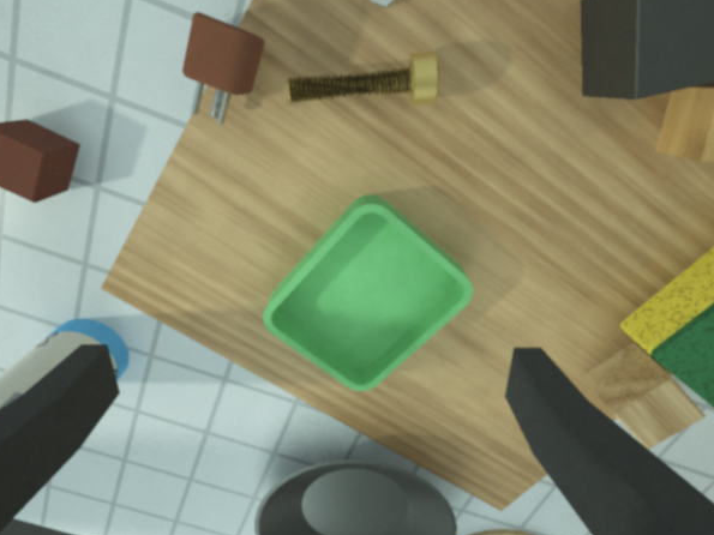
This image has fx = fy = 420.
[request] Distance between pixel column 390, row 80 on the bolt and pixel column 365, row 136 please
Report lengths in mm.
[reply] 32
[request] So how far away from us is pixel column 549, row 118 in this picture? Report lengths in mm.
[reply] 214
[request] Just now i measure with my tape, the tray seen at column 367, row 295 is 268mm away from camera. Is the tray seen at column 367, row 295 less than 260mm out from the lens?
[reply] no
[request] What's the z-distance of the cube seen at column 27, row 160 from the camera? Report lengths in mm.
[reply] 204
